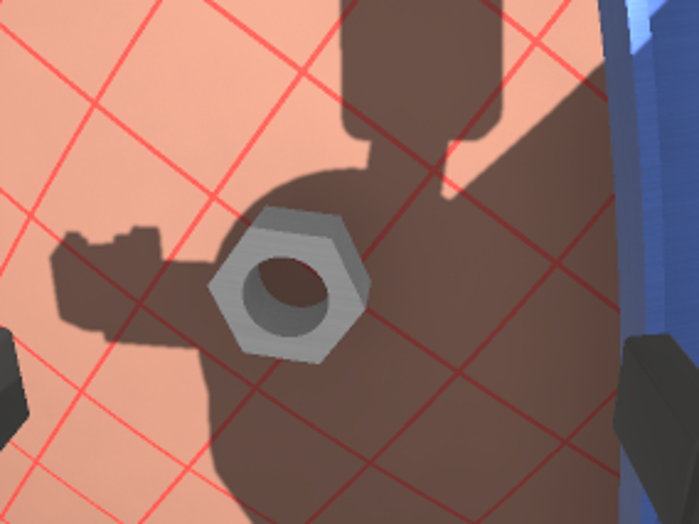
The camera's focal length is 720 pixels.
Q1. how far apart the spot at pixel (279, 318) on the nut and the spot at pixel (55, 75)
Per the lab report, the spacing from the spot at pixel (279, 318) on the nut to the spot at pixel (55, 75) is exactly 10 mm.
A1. It looks closer to 10.1 centimetres, so I'd double-check that 10 mm.

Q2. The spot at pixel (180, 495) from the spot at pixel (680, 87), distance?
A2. 21.9 centimetres

